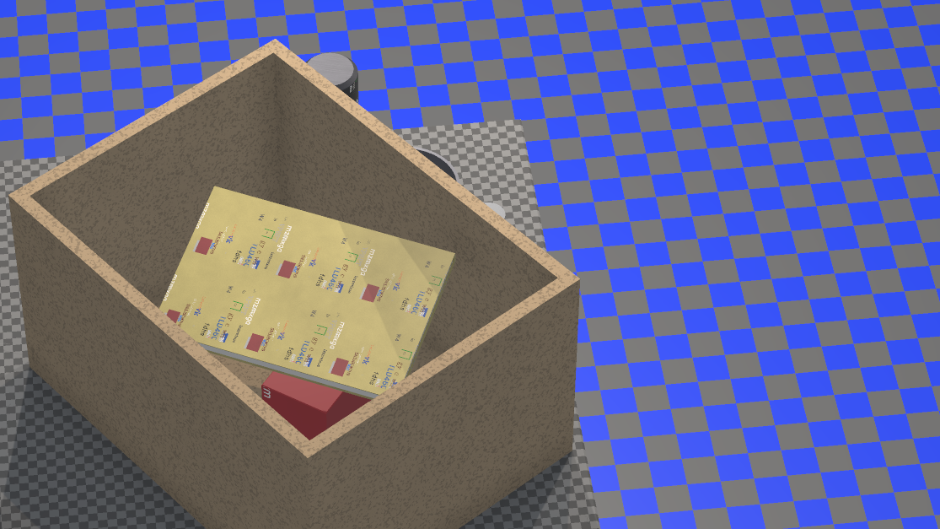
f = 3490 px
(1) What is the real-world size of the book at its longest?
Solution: about 0.23m
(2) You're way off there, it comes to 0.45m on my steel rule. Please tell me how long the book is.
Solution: 0.45m
